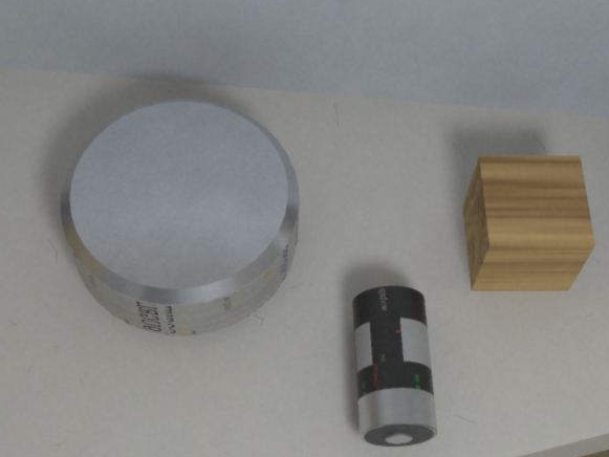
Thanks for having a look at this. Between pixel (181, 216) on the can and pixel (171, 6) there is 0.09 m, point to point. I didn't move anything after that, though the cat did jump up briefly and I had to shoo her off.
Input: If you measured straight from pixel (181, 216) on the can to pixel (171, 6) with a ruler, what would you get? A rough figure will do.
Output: 0.09 m.
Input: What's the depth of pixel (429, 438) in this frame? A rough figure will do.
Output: 0.38 m.
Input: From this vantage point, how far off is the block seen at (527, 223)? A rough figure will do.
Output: 0.39 m.
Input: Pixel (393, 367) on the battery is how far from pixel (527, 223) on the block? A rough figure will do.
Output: 0.07 m.
